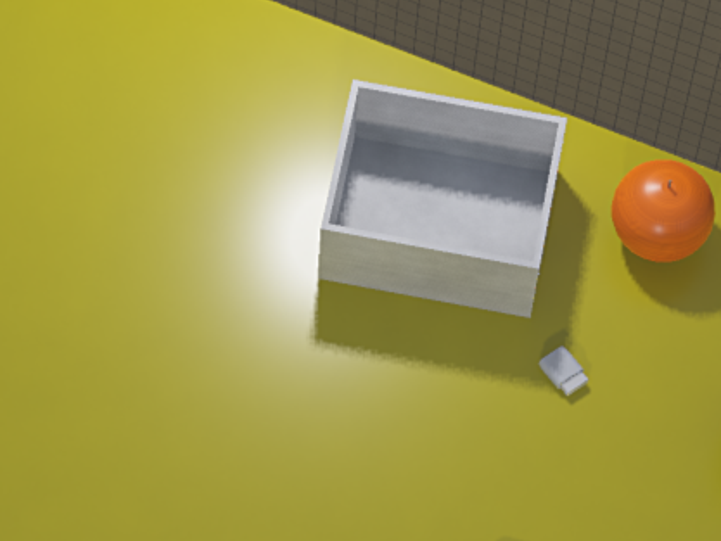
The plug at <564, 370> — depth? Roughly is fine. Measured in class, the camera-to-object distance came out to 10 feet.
10 feet

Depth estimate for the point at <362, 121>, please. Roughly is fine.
10 feet

